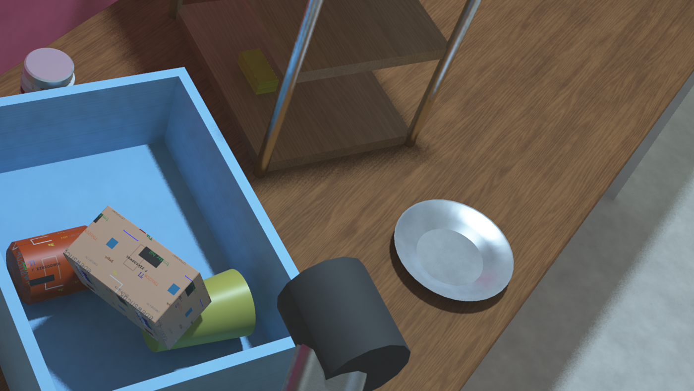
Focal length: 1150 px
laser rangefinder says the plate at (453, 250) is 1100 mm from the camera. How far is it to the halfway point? 550 mm
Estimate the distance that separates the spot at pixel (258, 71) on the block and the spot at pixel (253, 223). about 240 mm
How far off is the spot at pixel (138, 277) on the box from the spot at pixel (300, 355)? about 260 mm
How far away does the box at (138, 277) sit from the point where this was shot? about 857 mm
